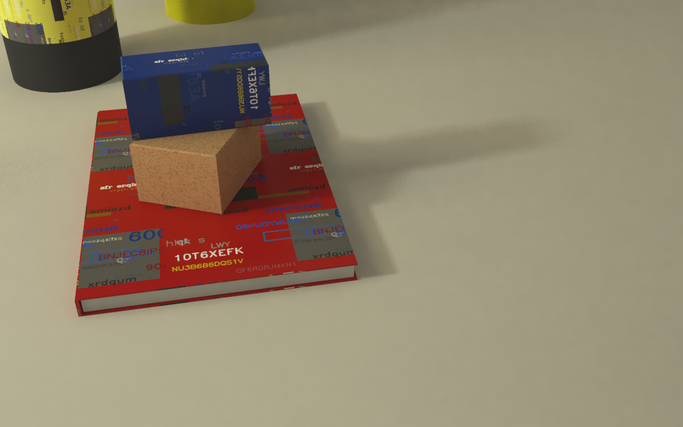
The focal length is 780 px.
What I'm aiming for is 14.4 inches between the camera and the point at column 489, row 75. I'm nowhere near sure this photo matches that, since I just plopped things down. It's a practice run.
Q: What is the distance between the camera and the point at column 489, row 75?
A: The depth is 25 inches.
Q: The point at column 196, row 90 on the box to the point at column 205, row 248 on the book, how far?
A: My estimate is 3.5 inches.
